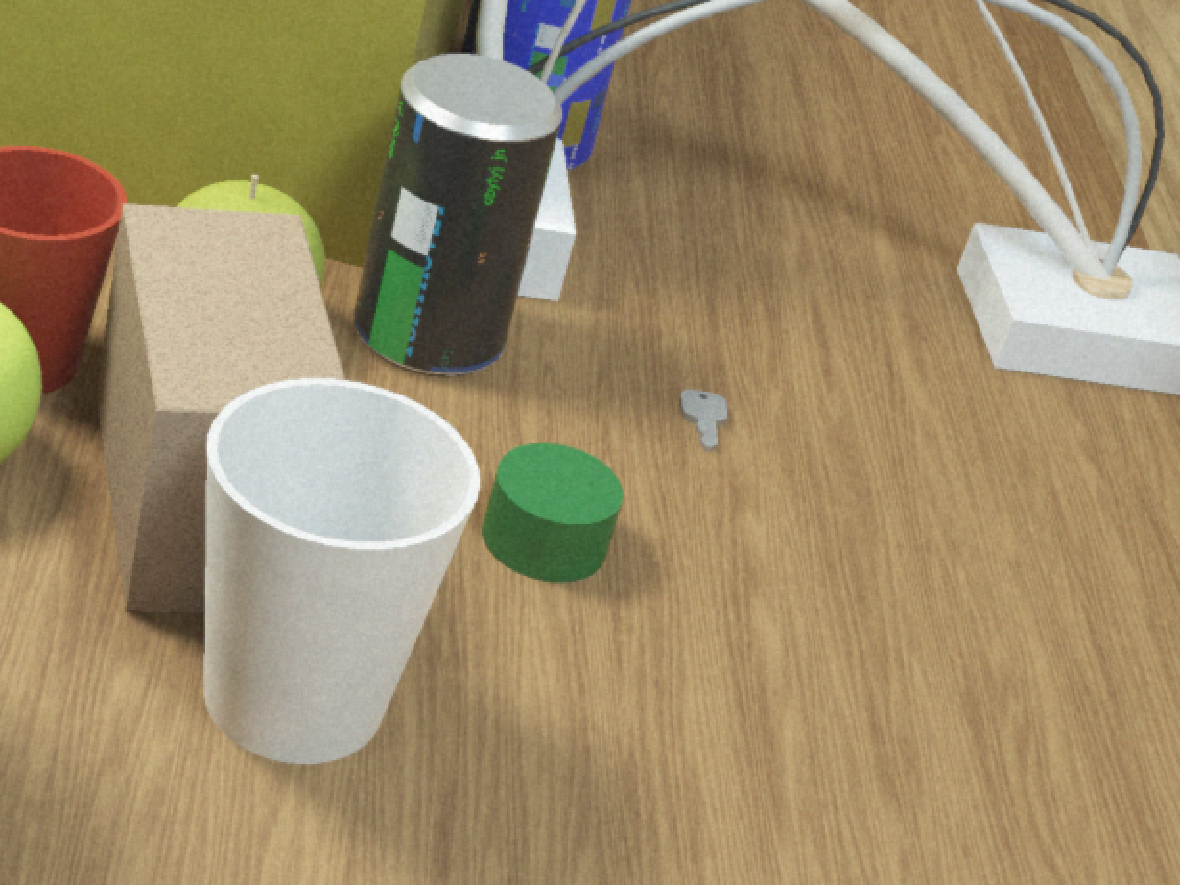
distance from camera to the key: 99.4 centimetres
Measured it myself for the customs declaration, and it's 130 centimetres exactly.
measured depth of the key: 130 centimetres
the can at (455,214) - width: 8.3 centimetres
